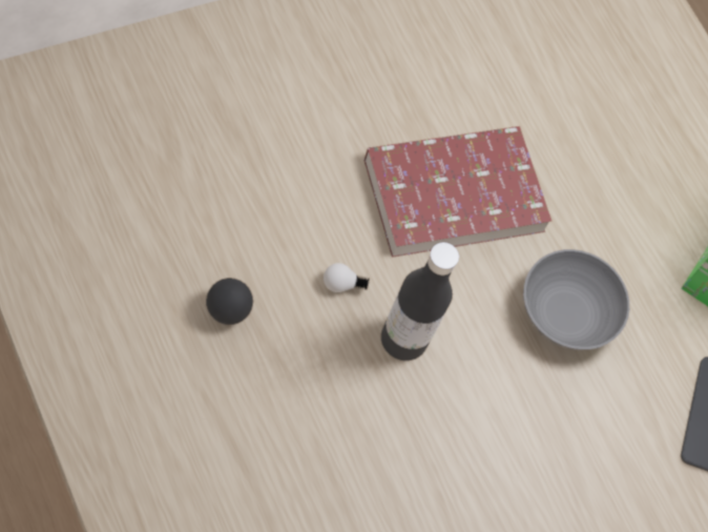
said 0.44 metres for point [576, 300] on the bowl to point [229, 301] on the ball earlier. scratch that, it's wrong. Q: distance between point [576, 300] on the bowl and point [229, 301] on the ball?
Approx. 0.45 metres.
